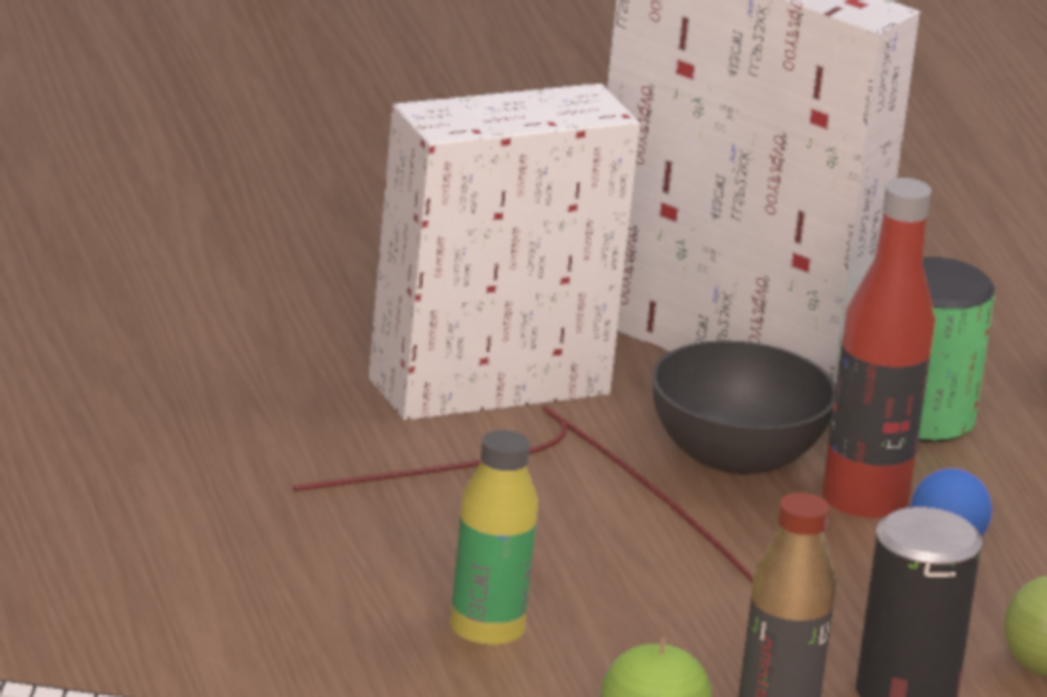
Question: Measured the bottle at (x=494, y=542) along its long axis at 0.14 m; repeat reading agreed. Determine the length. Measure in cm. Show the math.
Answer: Physical span ≈ 14.0 cm (your figure)
No estimate is needed, so the answer is 14.0 cm.
